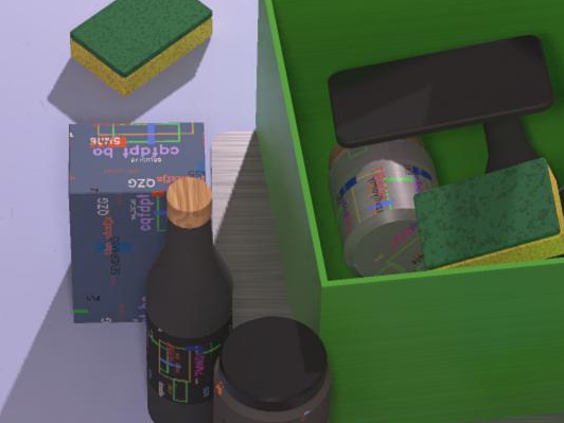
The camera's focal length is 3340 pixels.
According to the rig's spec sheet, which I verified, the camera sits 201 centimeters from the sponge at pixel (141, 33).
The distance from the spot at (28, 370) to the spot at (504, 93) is 31 centimeters.
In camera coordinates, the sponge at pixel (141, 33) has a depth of 201 centimeters.
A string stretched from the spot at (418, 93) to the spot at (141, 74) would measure 20 centimeters.
